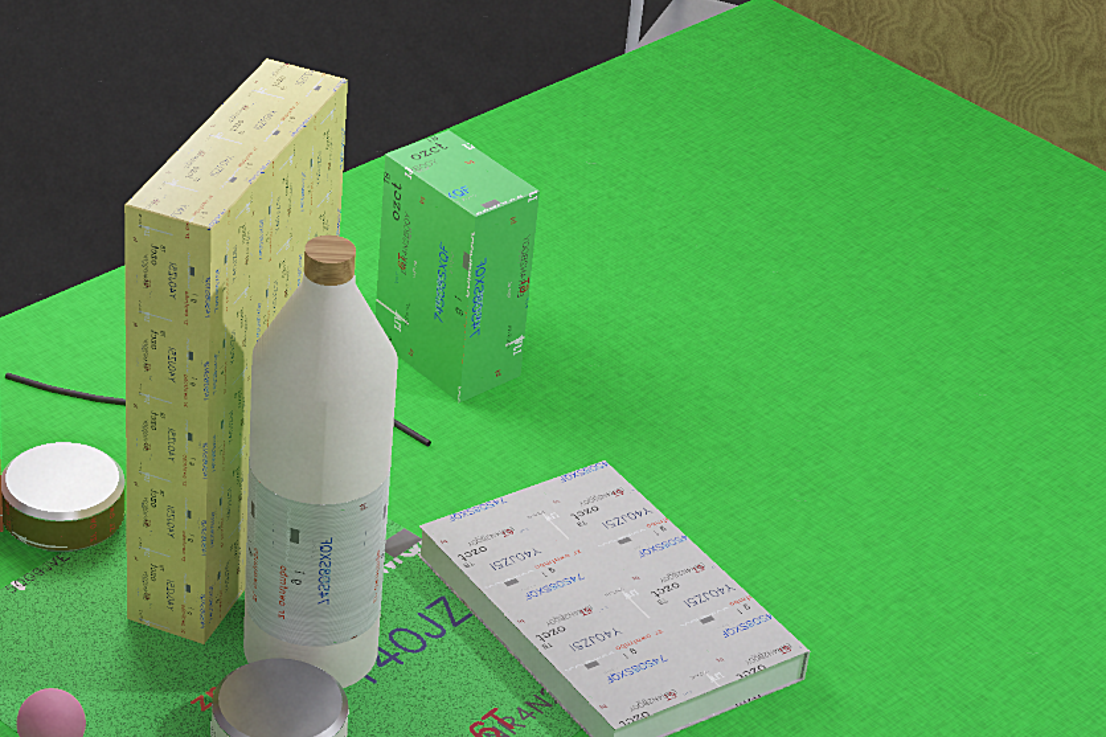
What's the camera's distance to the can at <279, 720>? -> About 1.67m
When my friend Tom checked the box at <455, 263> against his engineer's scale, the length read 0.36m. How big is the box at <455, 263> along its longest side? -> 0.36m
